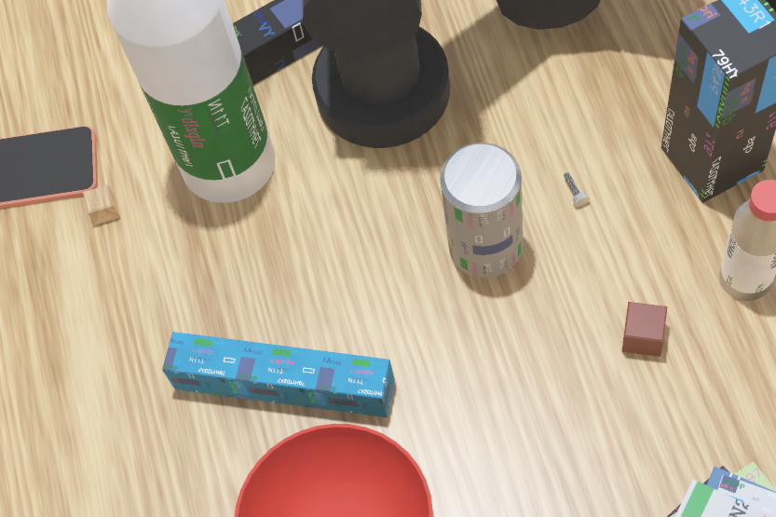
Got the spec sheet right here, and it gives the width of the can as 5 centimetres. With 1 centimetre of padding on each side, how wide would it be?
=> 7 centimetres.
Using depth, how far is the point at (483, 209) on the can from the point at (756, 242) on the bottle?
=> 17 centimetres.
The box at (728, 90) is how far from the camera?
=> 81 centimetres.
